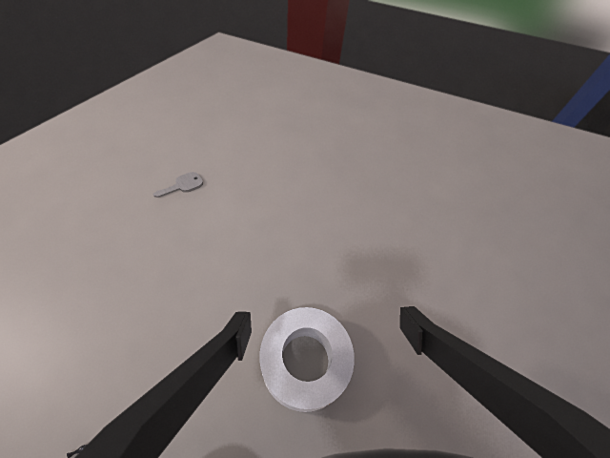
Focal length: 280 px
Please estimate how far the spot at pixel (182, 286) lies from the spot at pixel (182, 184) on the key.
Roughly 11.2 cm.
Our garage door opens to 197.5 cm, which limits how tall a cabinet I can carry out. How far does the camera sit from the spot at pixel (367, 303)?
Roughly 21.9 cm.
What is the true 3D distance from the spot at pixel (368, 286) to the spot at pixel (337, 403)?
Roughly 8.7 cm.
